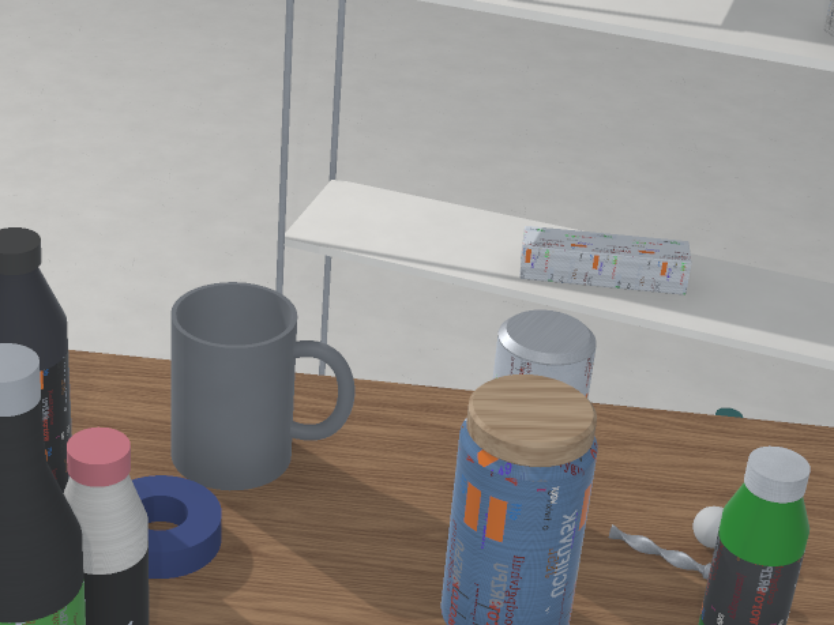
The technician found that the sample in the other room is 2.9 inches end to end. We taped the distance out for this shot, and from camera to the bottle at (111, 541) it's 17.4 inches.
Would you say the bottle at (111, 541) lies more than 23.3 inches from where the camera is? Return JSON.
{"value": false}
